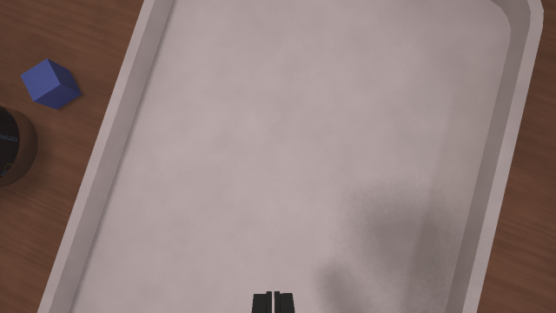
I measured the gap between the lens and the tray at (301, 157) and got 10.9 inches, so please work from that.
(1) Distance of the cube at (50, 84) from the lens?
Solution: 11.1 inches.
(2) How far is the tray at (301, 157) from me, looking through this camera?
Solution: 10.9 inches.
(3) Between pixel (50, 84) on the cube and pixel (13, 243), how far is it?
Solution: 5.5 inches.
